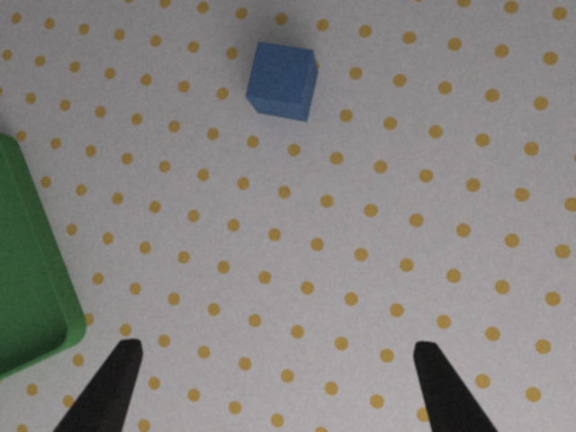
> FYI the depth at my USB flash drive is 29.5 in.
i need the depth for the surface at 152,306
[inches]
13.7 in.
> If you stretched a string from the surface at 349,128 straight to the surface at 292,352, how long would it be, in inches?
6.7 in.
